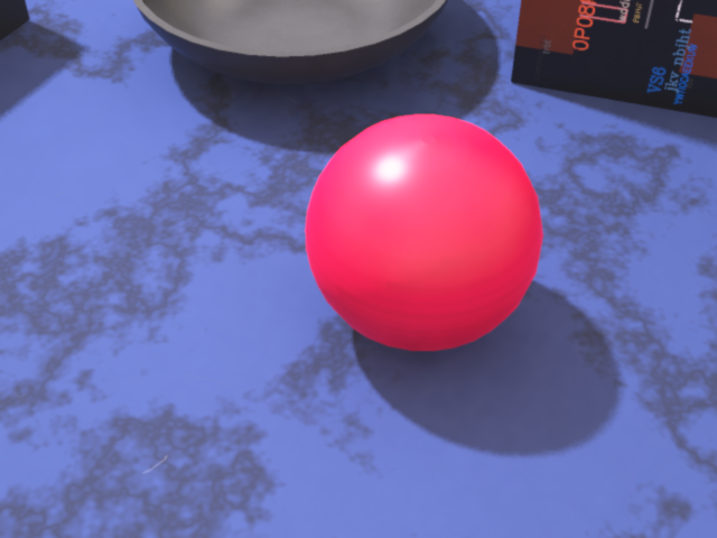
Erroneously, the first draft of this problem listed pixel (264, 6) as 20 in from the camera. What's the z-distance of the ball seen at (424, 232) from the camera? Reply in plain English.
Along the camera's viewing axis, the ball seen at (424, 232) is 10 in out.
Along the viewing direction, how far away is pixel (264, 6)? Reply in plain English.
Measured from the camera, pixel (264, 6) is 17 in away.
